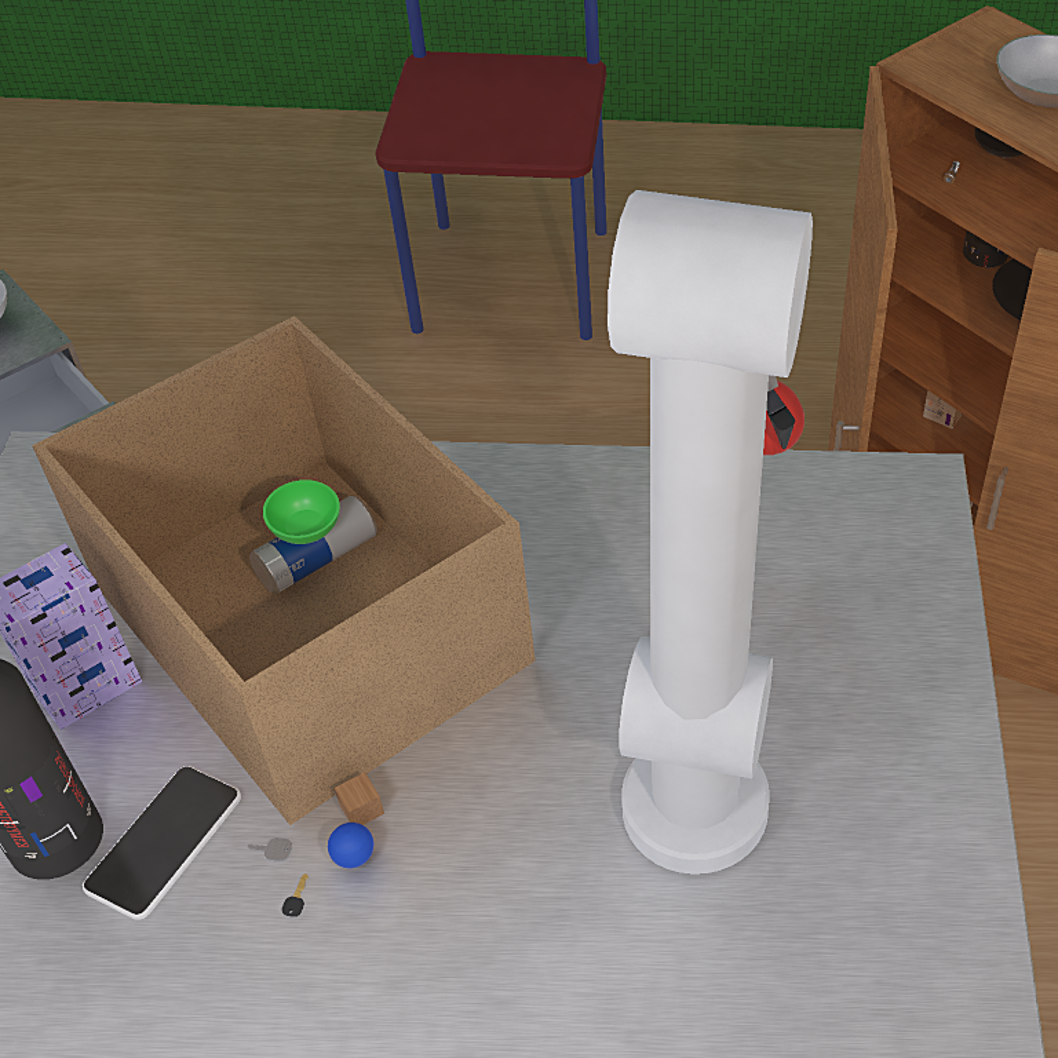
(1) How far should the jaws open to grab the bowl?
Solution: 0.08 m wide.
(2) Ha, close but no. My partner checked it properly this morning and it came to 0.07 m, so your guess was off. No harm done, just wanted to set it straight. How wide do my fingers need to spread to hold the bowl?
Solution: It's 0.07 m, as stated.
